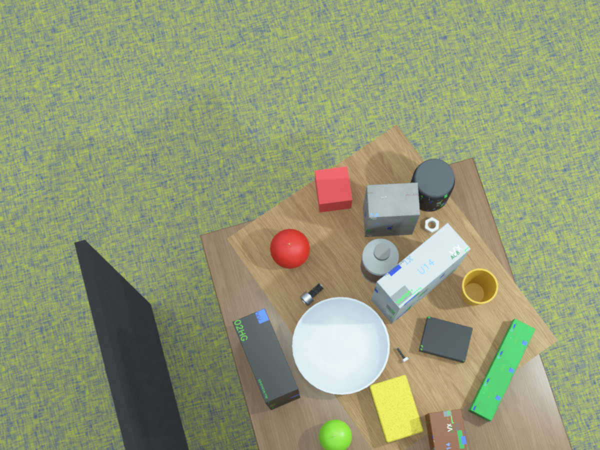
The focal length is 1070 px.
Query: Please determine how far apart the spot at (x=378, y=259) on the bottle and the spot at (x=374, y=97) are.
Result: Around 0.96m.
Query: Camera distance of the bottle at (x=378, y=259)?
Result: Around 1.92m.
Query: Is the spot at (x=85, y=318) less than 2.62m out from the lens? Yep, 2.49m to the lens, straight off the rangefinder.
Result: Yes.
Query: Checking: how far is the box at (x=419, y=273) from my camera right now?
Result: Around 1.73m.
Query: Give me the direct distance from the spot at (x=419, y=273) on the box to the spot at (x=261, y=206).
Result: Around 0.87m.
